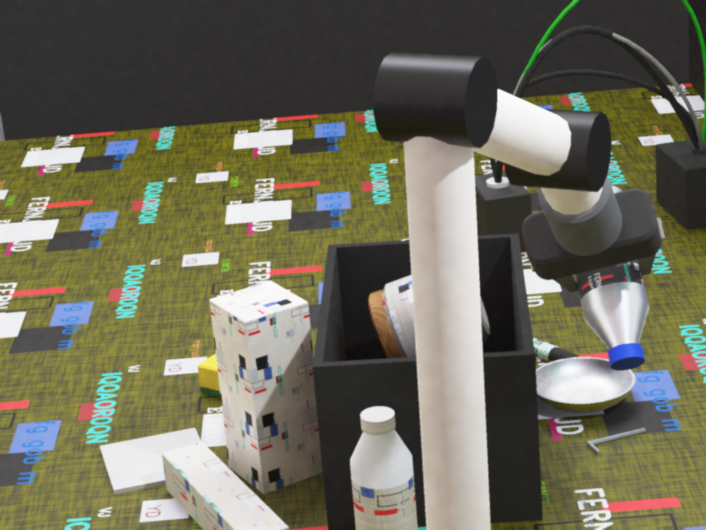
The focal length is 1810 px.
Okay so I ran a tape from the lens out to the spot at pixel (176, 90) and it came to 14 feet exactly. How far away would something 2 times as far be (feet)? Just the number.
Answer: 28
